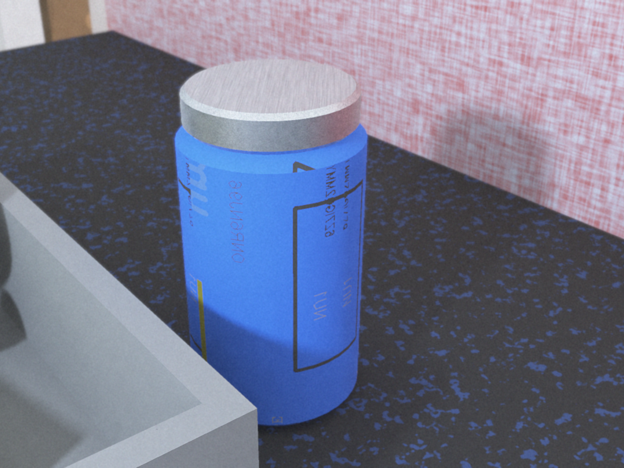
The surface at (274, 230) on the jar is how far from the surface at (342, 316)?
2.1 inches
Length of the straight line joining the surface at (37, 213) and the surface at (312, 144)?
5.3 inches
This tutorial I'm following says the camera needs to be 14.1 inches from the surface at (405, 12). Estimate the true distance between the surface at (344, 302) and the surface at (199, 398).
3.7 inches
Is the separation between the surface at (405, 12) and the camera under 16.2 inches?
no
